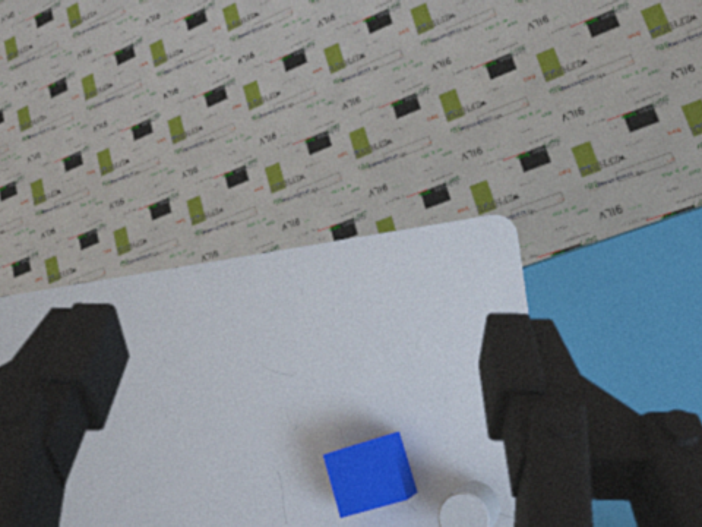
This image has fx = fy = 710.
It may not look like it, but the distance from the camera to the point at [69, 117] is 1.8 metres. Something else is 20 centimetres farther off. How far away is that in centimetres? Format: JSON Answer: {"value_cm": 200}
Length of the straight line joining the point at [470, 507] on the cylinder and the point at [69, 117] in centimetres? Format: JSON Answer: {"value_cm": 160.8}
